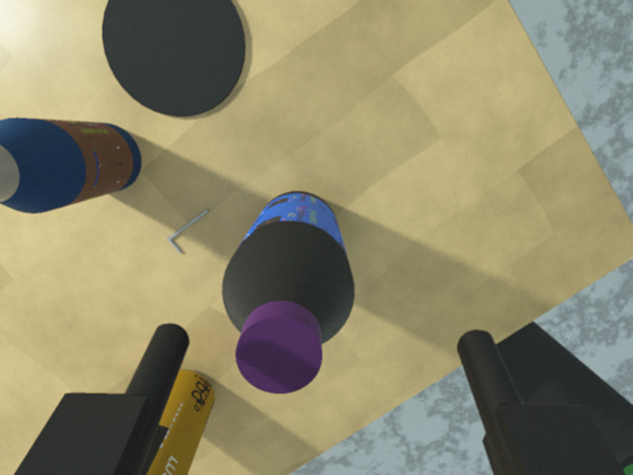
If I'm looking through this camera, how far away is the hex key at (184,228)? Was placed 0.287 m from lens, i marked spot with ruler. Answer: 0.287 m
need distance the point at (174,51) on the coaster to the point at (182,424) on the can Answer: 0.251 m
